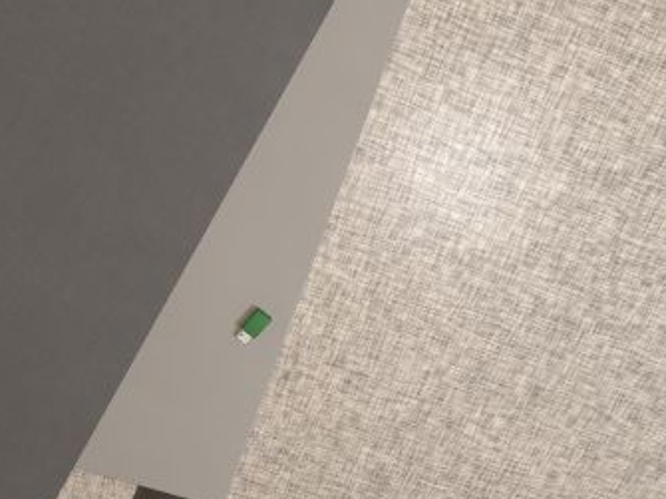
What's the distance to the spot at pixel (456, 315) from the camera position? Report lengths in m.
Estimated at 1.145 m.

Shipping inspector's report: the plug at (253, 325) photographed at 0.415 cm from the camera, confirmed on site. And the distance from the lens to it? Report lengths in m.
0.415 cm can't be right. It looks like about 0.415 m.

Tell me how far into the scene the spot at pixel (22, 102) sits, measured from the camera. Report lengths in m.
Roughly 0.376 m.

